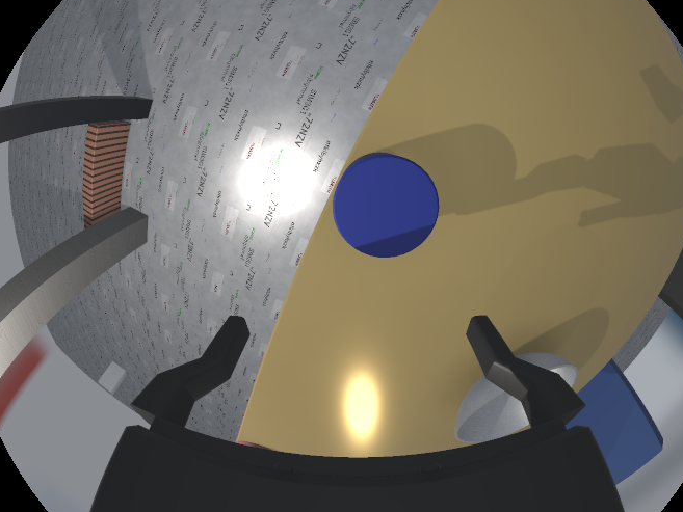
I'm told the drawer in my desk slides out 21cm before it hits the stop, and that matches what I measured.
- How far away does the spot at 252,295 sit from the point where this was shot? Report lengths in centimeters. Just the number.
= 114.3
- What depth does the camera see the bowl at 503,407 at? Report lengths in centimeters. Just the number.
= 22.9
